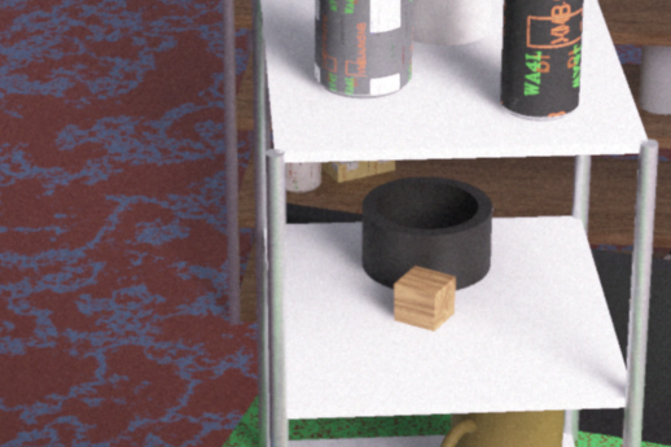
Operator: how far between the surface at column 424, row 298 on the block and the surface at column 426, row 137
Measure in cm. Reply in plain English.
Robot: roughly 19 cm
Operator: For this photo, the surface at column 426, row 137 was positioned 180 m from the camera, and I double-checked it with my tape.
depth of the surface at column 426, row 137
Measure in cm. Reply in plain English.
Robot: That 180 m doesn't fit this picture. I'd estimate 184 cm.
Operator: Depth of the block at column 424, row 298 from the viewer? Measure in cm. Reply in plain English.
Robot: Maybe 200 cm.
